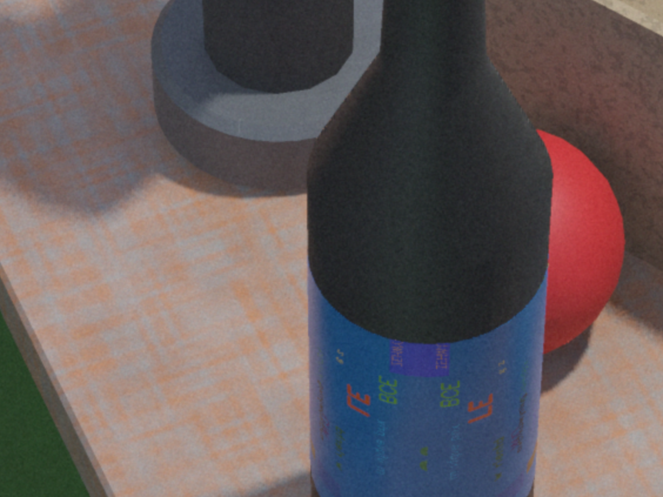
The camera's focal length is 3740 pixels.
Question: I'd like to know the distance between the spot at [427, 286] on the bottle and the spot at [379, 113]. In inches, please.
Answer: 2.3

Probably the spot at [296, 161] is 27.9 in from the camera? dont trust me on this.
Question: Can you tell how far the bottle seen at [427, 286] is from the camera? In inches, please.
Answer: 44.6

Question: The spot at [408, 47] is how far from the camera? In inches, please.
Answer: 42.8

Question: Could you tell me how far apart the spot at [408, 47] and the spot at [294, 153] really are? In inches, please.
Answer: 11.3

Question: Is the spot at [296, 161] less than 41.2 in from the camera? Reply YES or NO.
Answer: NO

